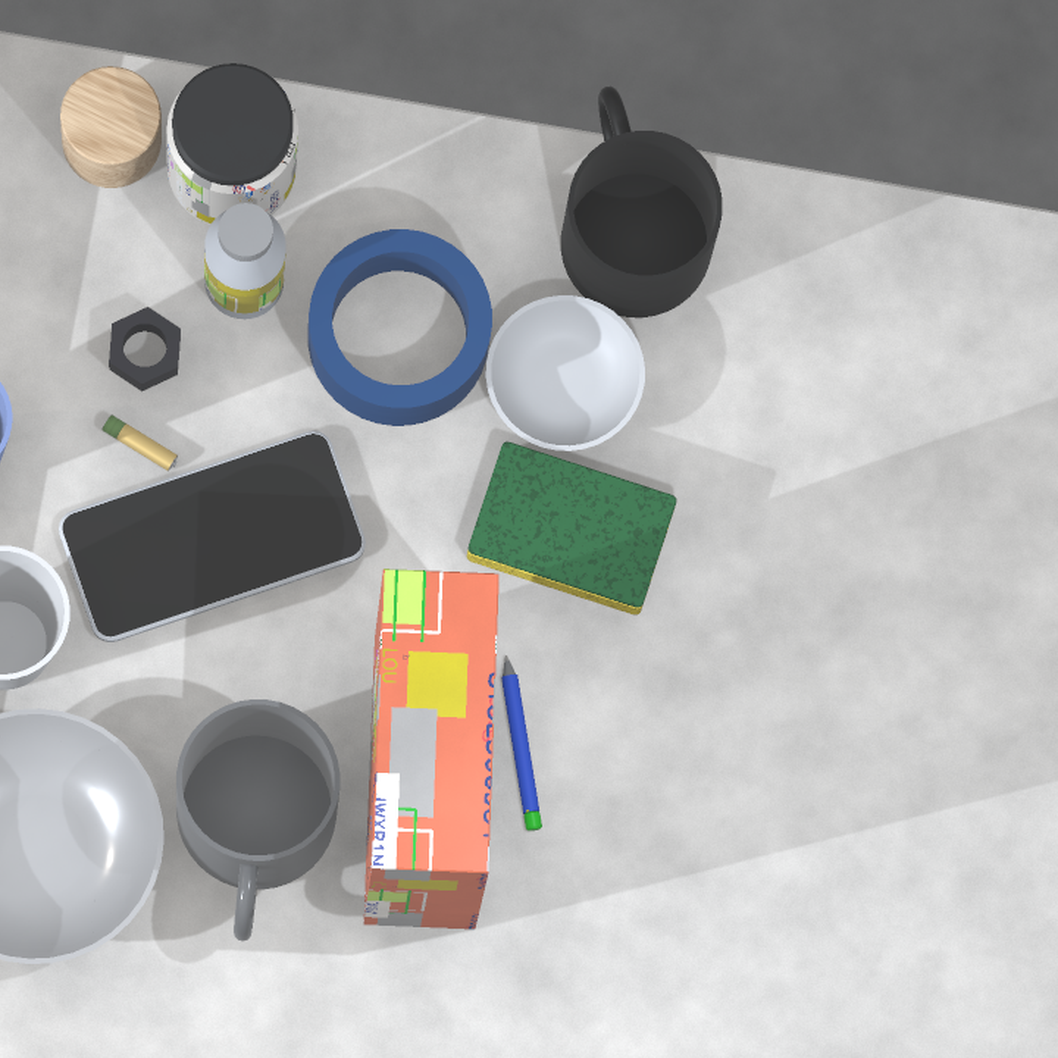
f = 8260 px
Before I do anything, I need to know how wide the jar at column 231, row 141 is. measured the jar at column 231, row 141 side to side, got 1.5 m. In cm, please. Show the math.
1.5 m can't be right, so I'll go by the picture.
Distance from the camera ≈ 453.3 cm
Edge pixels: (168, 144), (297, 144)
Span in the image = 297 - 168 = 129 px
Real span = distance from the camera * span in the image / focal length = 453.3 * 129 / 8260 = 7.1 cm
